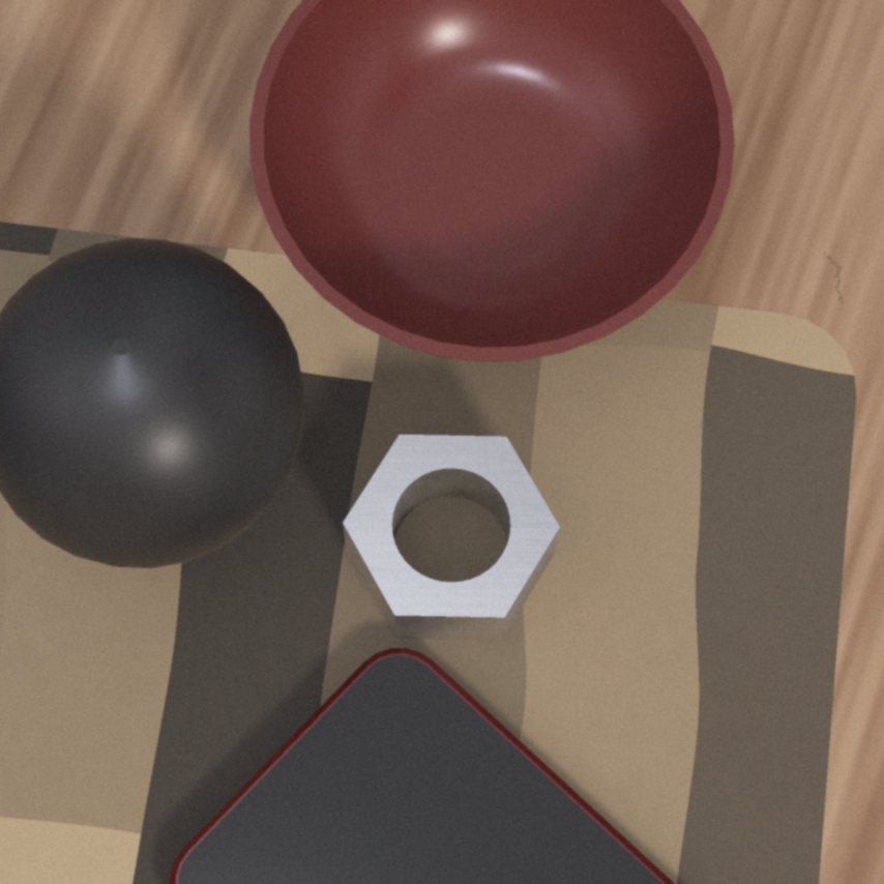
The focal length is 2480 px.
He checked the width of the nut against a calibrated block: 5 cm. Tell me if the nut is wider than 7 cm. nope
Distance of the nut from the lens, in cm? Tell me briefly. 60 cm.
